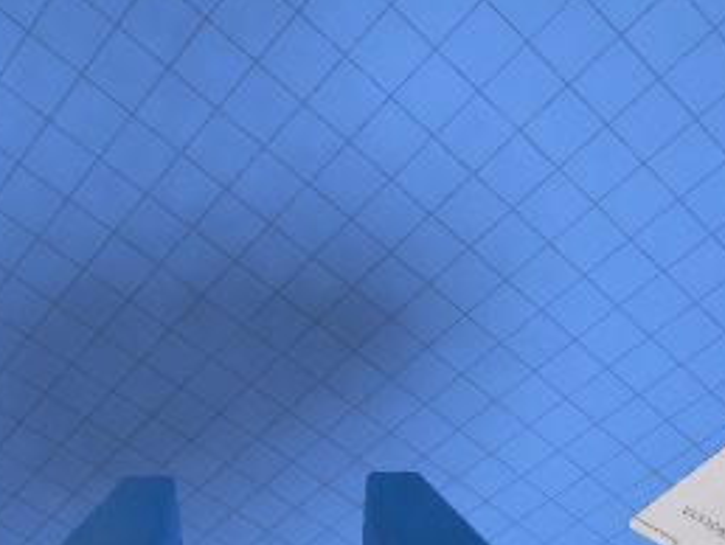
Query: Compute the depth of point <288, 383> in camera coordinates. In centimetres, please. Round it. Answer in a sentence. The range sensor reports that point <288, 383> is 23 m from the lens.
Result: That 23 m doesn't fit this picture. I'd estimate 23 centimeters.
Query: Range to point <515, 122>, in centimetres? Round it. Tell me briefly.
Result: Close to 20 centimeters.
